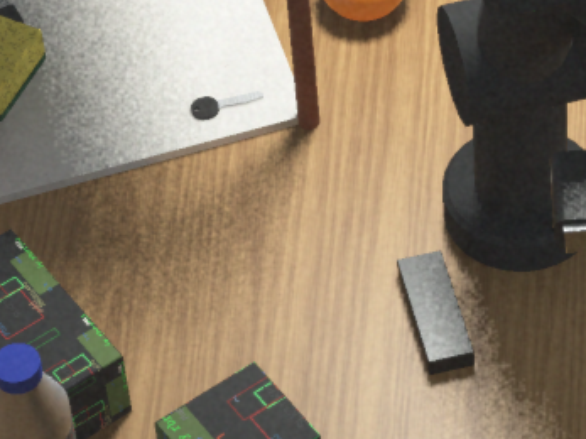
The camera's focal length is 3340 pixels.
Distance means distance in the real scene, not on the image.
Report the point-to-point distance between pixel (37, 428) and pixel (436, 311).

0.31 m

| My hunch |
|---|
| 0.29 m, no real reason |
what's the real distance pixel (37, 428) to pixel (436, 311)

0.31 m

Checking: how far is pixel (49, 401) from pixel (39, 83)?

0.39 m

